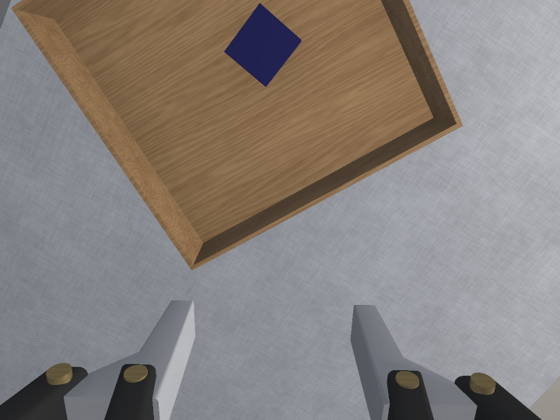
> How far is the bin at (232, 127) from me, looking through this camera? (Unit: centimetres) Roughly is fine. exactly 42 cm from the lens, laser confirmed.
42 cm
